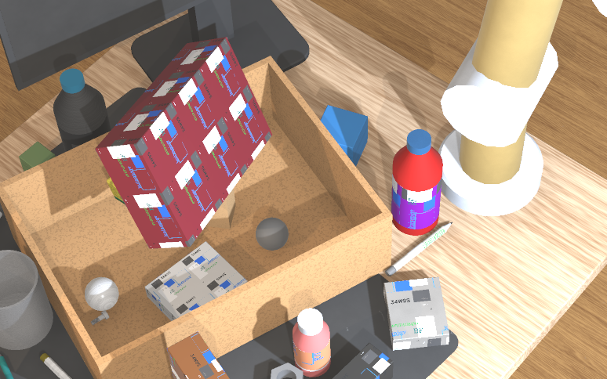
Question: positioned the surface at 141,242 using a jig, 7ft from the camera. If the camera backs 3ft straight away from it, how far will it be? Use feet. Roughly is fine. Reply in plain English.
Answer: That would be 10ft.

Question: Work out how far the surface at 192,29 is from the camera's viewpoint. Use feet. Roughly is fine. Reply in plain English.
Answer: Seen from the camera, the surface at 192,29 lies at a depth of 8ft.

